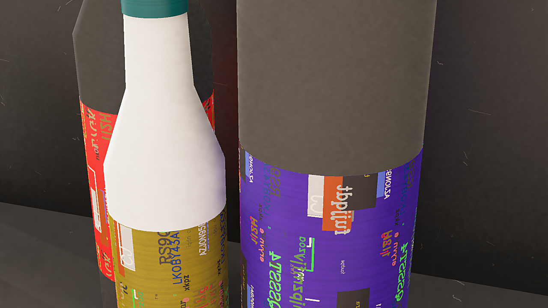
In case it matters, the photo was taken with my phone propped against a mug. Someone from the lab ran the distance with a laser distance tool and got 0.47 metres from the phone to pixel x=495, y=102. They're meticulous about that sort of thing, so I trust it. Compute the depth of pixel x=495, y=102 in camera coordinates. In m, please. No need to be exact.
0.47
